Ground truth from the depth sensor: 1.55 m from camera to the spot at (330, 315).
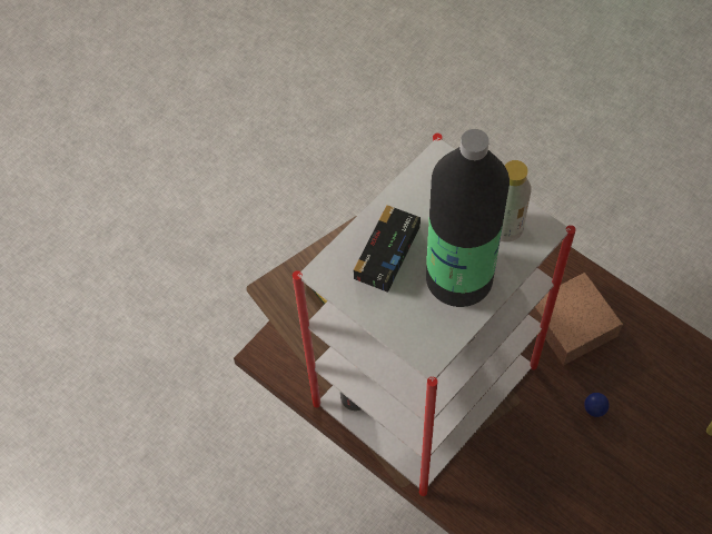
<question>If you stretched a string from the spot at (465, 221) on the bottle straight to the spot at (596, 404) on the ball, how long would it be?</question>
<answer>~0.64 m.</answer>
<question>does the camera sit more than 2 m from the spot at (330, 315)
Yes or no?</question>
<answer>No.</answer>
